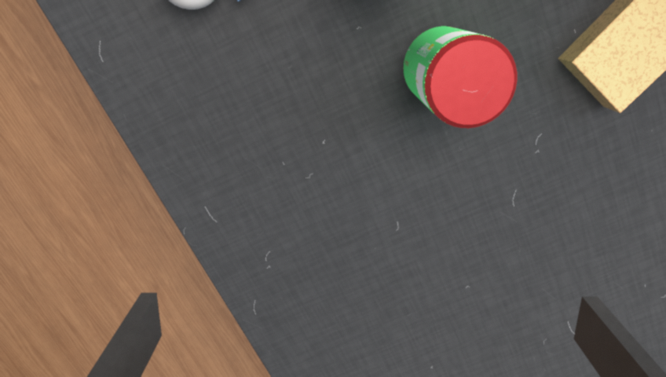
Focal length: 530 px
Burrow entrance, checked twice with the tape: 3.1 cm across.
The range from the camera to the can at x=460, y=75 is 41.2 cm.
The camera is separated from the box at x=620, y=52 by 48.8 cm.
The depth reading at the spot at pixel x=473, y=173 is 55.9 cm.
